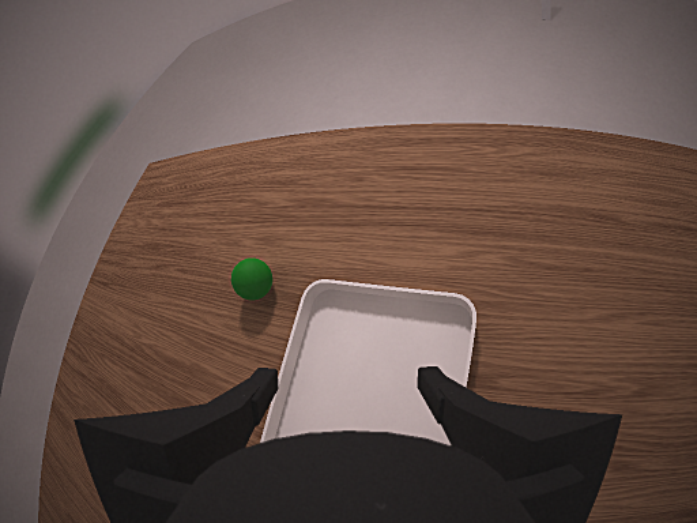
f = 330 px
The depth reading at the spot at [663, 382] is 16.5 centimetres.
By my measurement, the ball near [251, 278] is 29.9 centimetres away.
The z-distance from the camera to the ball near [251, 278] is 29.9 centimetres.
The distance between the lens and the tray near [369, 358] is 26.4 centimetres.
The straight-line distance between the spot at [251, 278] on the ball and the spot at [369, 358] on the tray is 13.2 centimetres.
